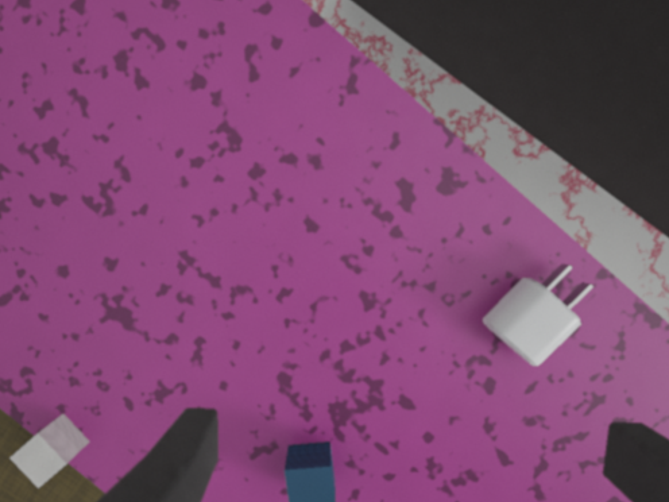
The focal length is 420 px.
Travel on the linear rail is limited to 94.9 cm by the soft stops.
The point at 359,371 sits 20.9 cm from the camera.
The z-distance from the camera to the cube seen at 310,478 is 19.1 cm.
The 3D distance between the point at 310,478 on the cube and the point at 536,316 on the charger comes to 12.4 cm.
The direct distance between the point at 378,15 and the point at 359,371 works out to 87.2 cm.
